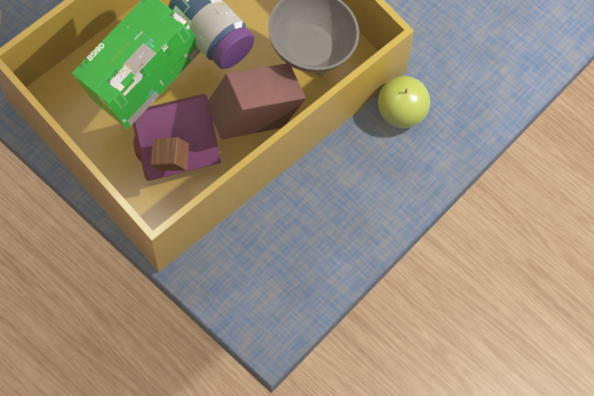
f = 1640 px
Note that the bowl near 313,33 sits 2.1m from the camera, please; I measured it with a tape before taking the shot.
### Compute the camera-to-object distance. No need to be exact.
2.1m.

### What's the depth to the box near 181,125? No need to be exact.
2.1m.

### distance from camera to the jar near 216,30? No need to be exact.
2m.

